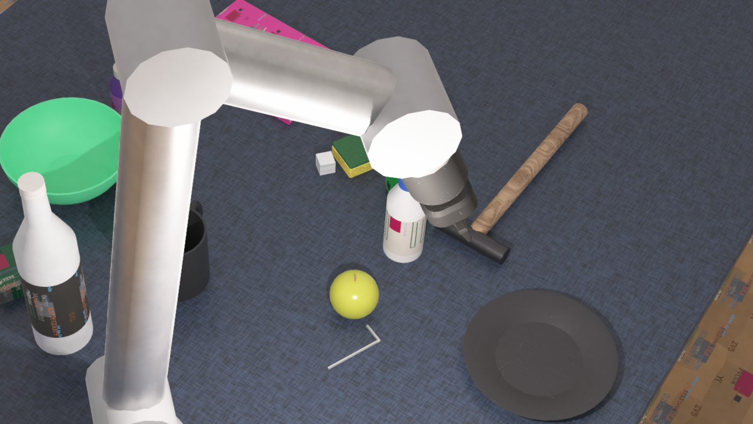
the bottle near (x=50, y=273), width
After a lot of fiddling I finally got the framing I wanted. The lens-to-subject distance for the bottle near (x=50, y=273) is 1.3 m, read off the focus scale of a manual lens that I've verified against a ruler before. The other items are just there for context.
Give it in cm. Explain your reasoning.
Depth = 130.0 cm (from the question)
Endpoints: (17, 270), (79, 255)
Size in pixels = √((79 - 17)² + (270 - 255)²) = 64 px
Focal length ≈ 1380 px
Real size = depth × size in pixels / focal length = 130.0 × 64 / 1380 = 6.0 cm
